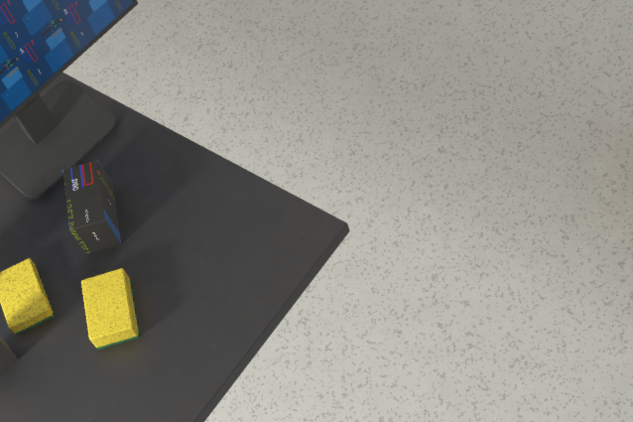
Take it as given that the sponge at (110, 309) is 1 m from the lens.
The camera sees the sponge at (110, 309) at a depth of 1 m.
